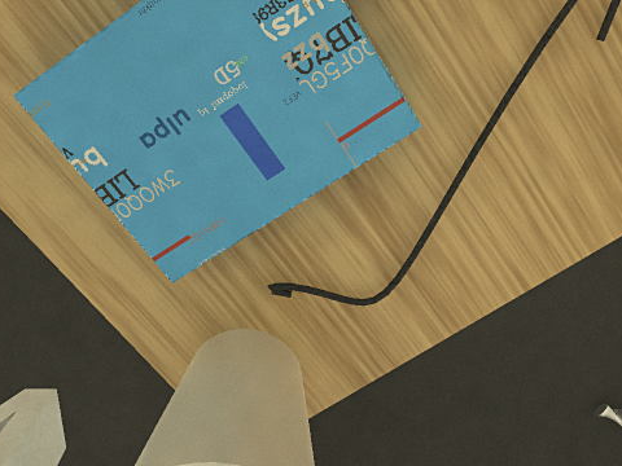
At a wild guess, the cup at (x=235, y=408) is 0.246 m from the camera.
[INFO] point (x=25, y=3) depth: 0.275 m
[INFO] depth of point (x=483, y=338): 0.33 m
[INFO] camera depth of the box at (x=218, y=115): 0.267 m
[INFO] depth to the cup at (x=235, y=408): 0.263 m
